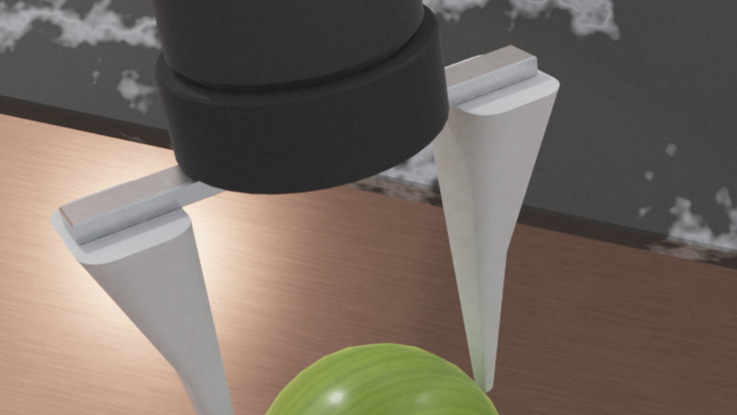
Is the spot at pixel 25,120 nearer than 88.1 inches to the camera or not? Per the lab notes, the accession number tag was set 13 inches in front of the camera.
Yes.
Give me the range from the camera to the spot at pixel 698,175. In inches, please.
~28.8 inches.
